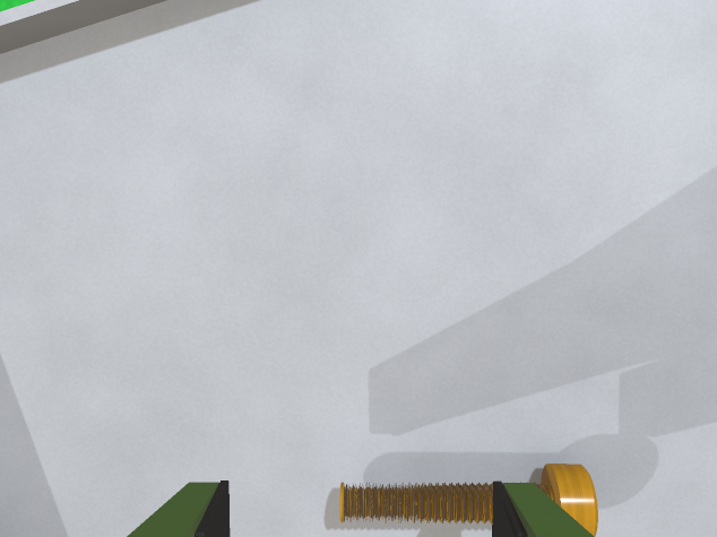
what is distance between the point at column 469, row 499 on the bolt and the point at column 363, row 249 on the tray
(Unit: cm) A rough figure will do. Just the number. 7
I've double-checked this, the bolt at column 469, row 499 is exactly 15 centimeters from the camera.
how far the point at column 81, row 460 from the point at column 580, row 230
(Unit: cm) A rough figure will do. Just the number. 13
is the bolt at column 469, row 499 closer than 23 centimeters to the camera Yes
